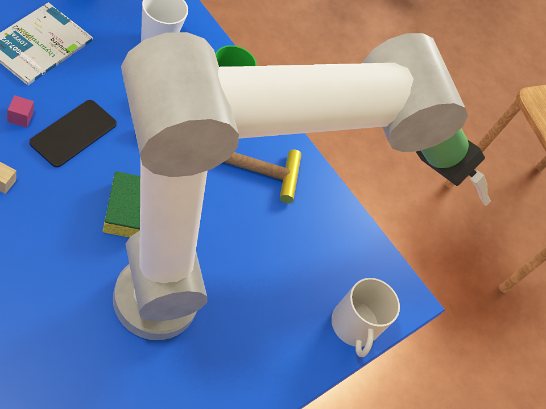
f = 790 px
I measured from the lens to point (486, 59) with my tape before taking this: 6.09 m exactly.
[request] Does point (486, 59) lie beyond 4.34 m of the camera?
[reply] Yes.
